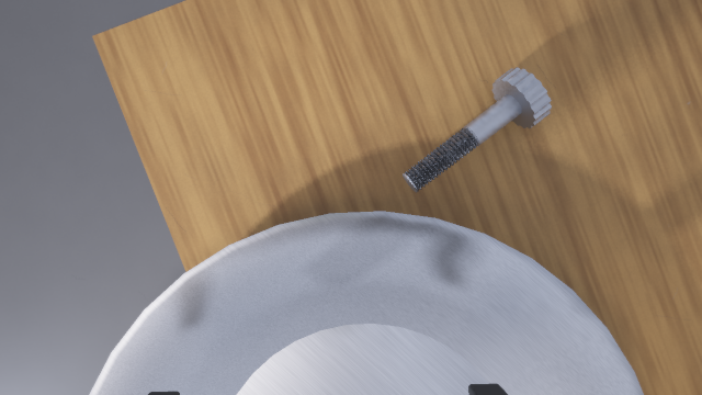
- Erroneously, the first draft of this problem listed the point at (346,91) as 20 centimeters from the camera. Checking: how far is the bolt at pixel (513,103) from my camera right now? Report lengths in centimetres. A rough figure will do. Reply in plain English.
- The depth at the bolt at pixel (513,103) is 16 centimeters.
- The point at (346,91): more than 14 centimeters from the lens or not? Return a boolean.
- True
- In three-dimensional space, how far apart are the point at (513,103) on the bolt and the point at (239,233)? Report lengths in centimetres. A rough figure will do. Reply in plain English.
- In the real scene, the point at (513,103) on the bolt and the point at (239,233) are separated by 12 centimeters, point to point.
